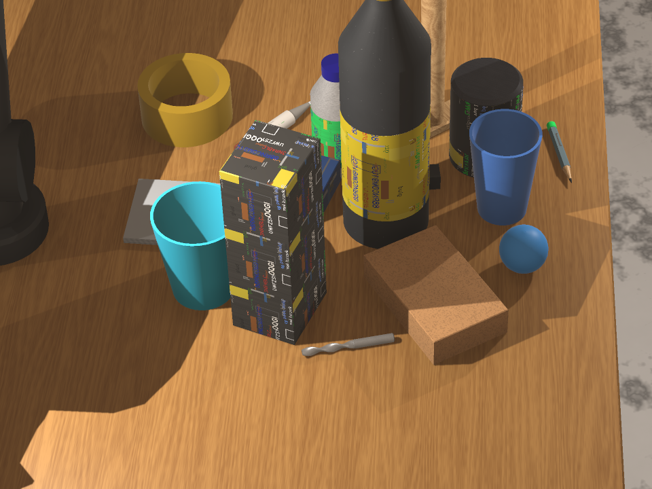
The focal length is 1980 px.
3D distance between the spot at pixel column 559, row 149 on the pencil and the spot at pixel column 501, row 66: 12 cm
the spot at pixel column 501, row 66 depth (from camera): 203 cm
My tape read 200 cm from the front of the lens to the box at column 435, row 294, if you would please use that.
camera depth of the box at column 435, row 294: 200 cm
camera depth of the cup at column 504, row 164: 204 cm
